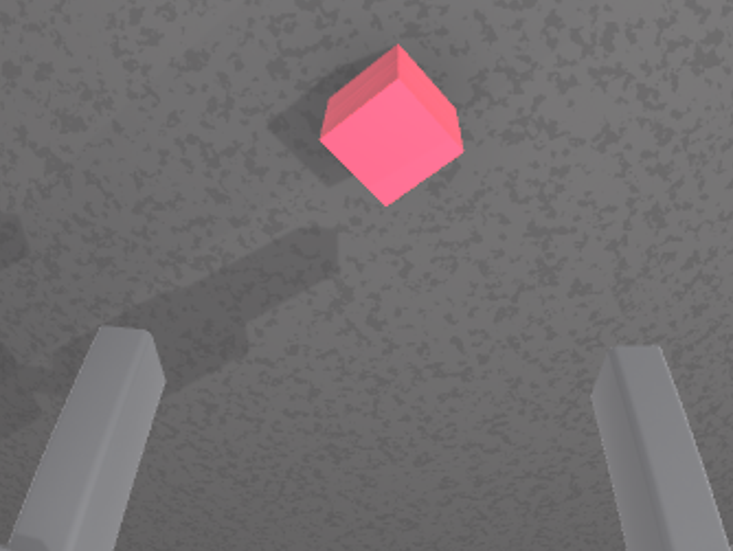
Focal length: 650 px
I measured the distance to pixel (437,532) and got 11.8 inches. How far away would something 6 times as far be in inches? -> 70.8 inches
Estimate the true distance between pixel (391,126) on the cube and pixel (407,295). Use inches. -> 2.9 inches
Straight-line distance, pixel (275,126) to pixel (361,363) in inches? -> 3.6 inches
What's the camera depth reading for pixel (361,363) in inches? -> 8.8 inches
